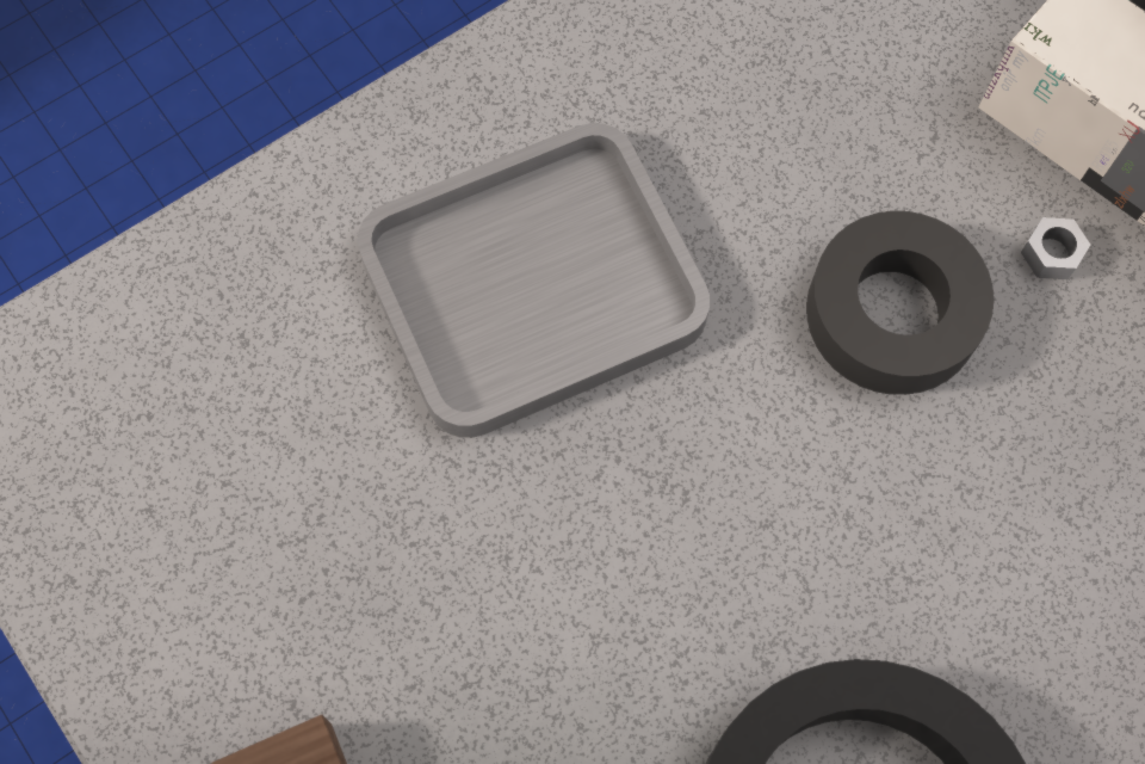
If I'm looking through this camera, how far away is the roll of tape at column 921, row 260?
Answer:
Roughly 56 cm.
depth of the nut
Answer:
It's roughly 57 cm from the lens.
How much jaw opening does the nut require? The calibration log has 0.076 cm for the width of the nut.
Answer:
I think there's been a mix-up: it looks like 2 cm, not 0.076 cm.
